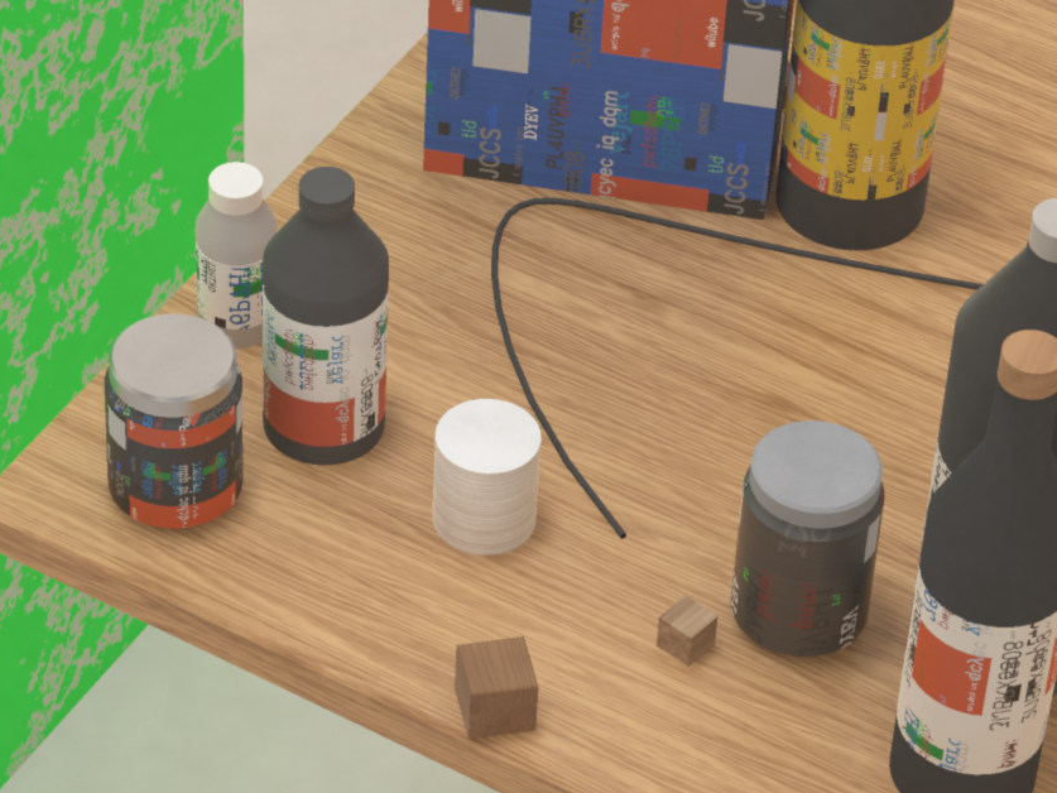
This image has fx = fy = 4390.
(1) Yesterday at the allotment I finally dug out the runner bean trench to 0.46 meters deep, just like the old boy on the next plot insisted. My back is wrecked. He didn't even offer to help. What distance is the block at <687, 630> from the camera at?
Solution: About 2.33 meters
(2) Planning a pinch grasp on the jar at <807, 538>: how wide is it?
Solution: About 0.07 meters
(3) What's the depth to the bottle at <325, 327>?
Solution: About 2.37 meters
